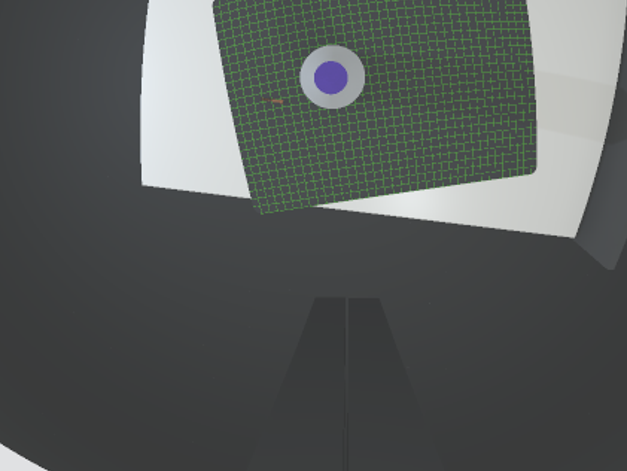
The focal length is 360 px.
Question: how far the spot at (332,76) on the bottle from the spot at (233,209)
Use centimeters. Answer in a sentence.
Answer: It comes to 111 cm.

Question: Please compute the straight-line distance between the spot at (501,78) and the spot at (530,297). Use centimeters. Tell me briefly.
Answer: Roughly 133.5 cm.

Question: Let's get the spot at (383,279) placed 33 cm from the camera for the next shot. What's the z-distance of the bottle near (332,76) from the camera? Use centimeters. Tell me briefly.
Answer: 29.4 cm from the camera.

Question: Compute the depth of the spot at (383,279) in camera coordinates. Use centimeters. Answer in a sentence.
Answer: The depth is 144.5 cm.

